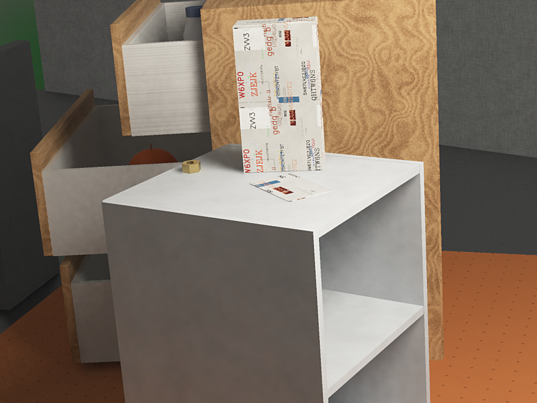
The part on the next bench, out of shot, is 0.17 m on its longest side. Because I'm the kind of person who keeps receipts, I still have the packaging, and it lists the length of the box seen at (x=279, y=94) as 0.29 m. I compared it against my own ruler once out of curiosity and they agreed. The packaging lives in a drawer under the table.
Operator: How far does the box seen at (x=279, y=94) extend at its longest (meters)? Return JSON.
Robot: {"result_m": 0.29}
